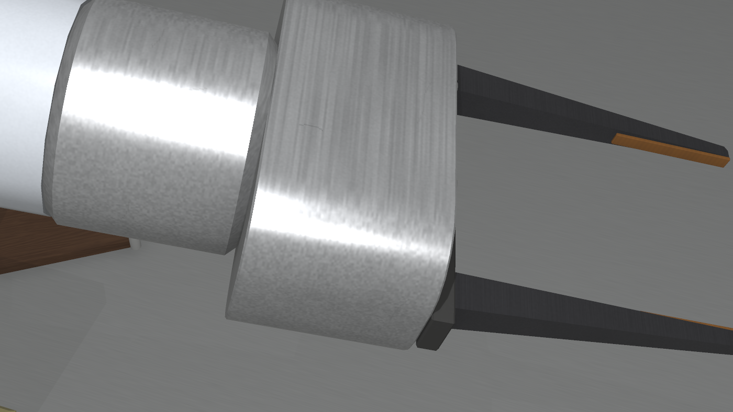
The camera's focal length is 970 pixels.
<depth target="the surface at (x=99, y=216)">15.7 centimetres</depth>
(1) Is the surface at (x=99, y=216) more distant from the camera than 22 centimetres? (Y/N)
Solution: N.
